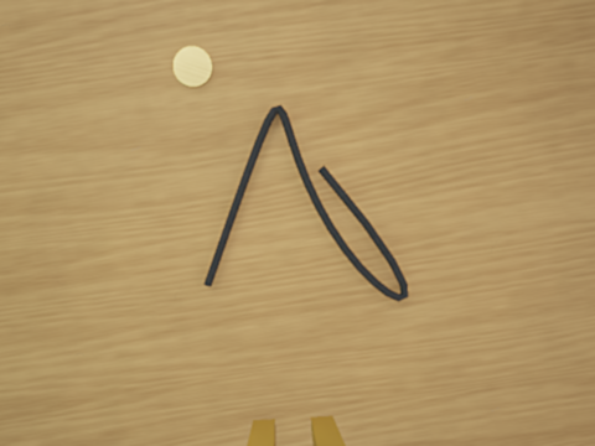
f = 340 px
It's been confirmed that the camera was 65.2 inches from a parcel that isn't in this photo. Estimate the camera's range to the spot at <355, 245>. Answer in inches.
8.5
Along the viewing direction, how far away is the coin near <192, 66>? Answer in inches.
7.7
